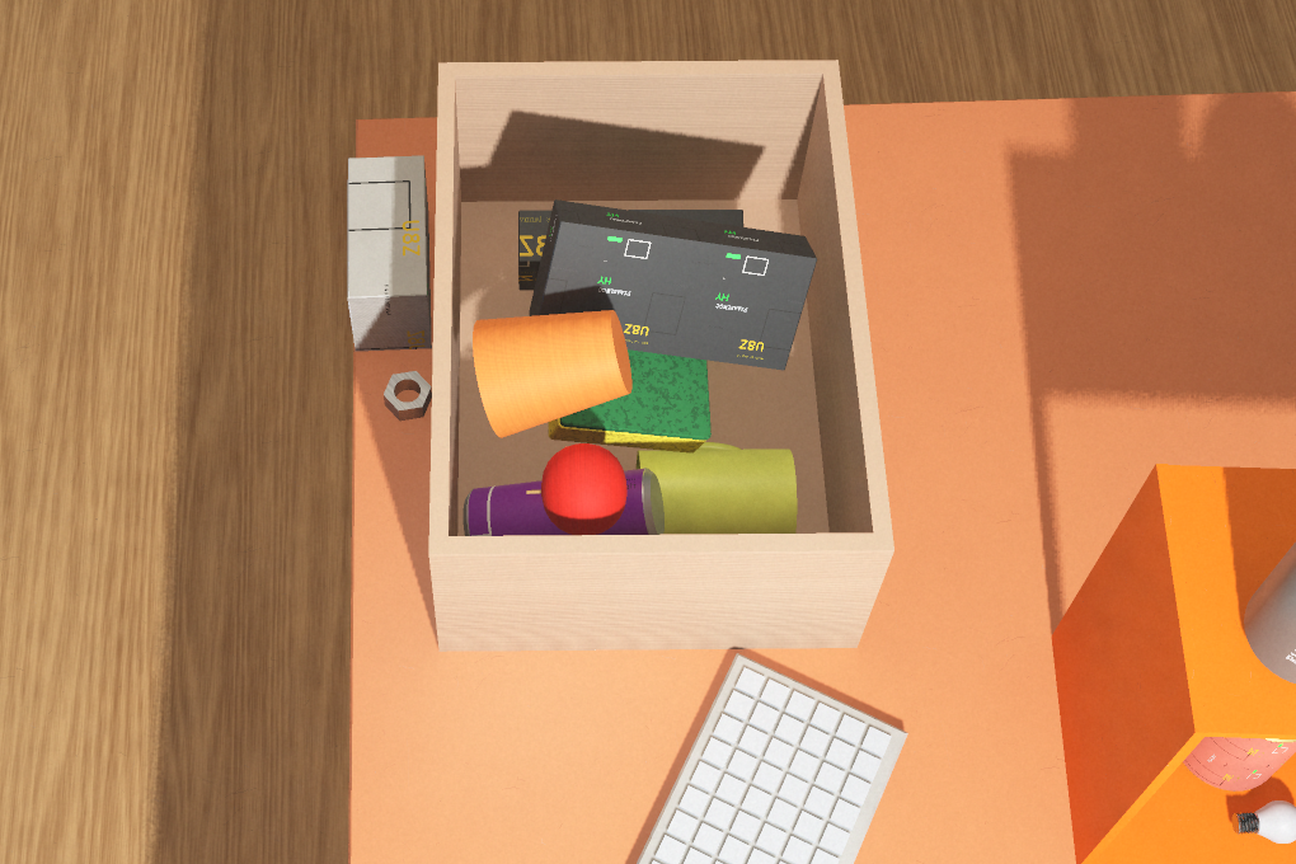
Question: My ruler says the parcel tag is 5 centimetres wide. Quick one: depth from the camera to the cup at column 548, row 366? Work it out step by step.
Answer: Physical size ≈ 6.9 cm
Opposite edges: (542, 315), (562, 416)
Size in pixels = sqrt((562 - 542)^2 + (416 - 315)^2) = 103 px
Focal length ≈ 1960 px
Distance from the camera = focal length * physical size / size in pixels = 1960 * 6.9 / 103 = 131.3 cm
